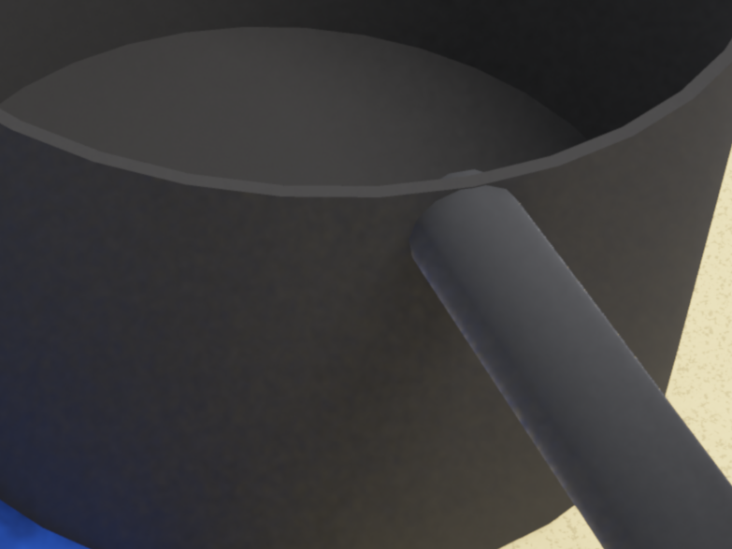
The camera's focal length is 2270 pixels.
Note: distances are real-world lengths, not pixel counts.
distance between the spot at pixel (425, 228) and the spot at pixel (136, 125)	19.4 cm.
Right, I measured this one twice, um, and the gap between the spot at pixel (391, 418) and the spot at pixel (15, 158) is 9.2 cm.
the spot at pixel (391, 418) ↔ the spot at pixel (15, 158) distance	9.2 cm.
